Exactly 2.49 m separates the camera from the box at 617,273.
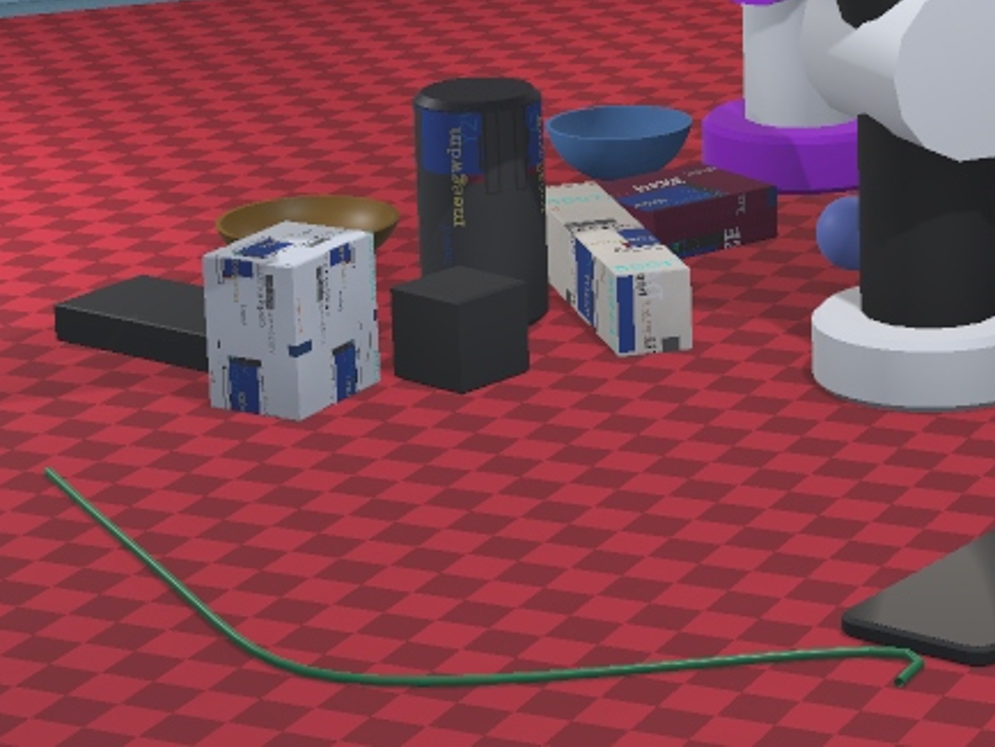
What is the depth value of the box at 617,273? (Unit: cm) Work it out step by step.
Depth = 249.0 cm (as stated)
So the depth is 249.0 cm.
